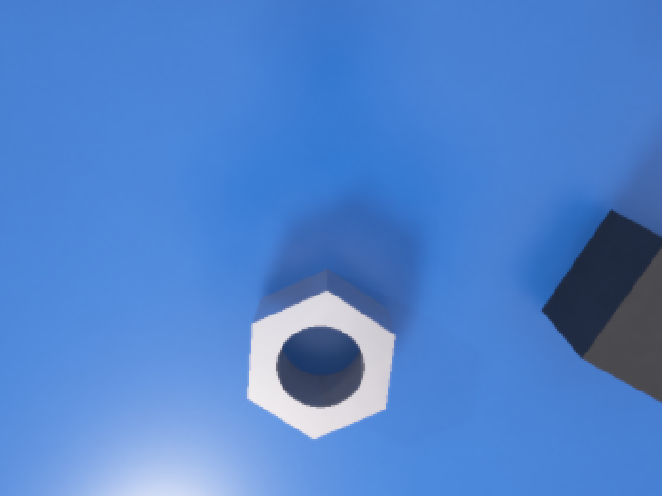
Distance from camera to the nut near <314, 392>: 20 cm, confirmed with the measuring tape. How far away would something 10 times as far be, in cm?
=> 200 cm.
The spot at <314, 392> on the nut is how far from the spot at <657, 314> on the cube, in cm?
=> 9.3 cm.
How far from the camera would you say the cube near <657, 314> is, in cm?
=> 16.9 cm.
